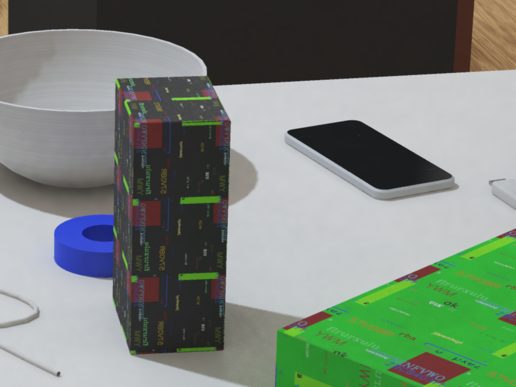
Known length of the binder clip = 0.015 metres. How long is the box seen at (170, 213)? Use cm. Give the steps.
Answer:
Distance from the camera ~ 168.9 cm
Endpoints: (169, 352), (173, 76)
Span in the image = sqrt((173 - 169)**2 + (352 - 76)**2) = 276 px
Focal length ~ 2580 px
Real span = distance from the camera * span in the image / focal length = 168.9 * 276 / 2580 = 18.1 cm
